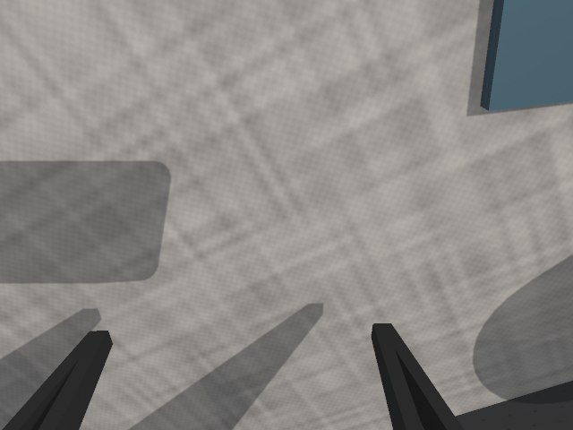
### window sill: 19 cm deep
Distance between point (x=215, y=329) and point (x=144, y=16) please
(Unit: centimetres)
9 cm.

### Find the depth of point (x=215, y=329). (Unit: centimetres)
12.4 cm.

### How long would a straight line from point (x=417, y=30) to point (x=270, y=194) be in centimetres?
5 cm.

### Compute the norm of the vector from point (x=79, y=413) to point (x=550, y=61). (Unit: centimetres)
12.1 cm.

